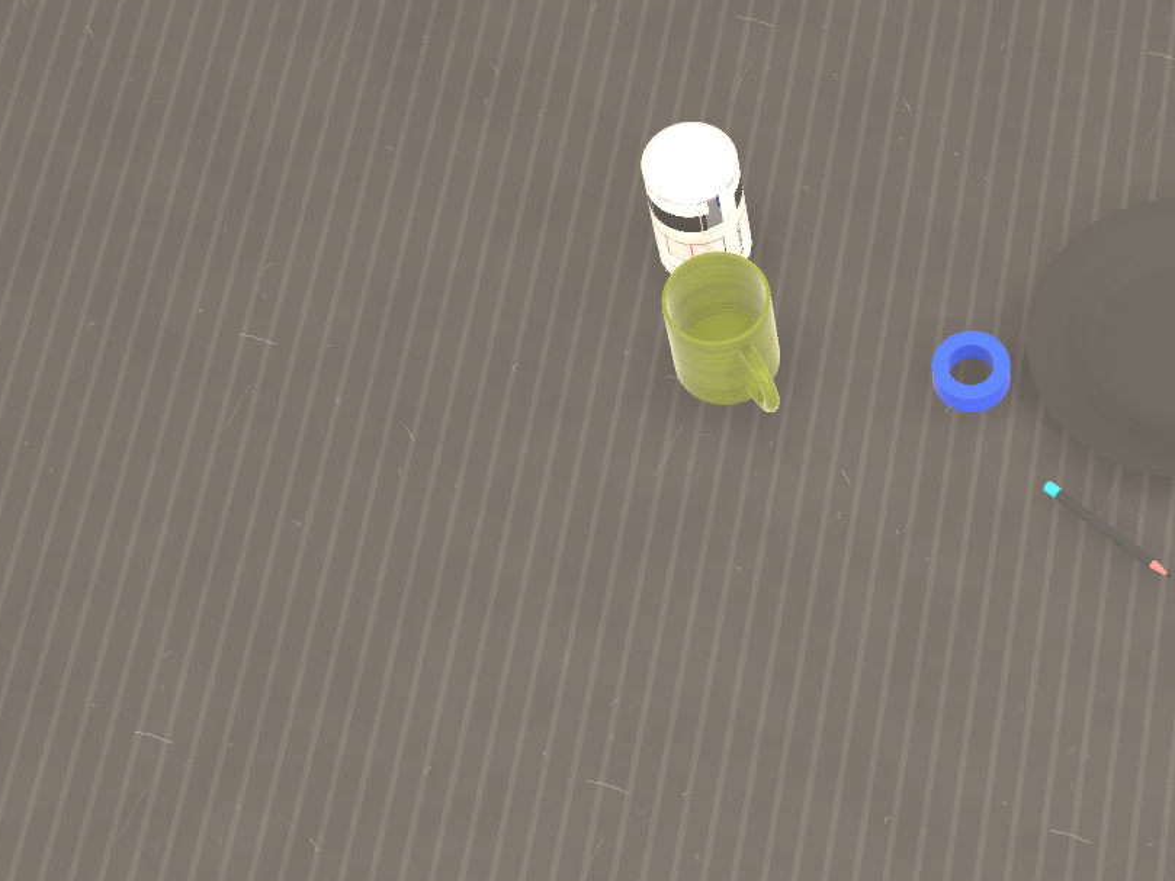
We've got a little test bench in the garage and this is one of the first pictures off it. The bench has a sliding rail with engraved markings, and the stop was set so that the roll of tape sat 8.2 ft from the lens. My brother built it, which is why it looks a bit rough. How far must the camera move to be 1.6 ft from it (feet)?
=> That would be 6.6 ft.
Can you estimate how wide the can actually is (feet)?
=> The width of the can is 0.2 ft.
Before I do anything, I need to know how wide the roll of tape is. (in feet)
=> The width across the roll of tape works out to 0.2 ft.
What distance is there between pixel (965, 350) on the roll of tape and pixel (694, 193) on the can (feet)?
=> The vector from pixel (965, 350) on the roll of tape to pixel (694, 193) on the can has a length of 0.7 ft.
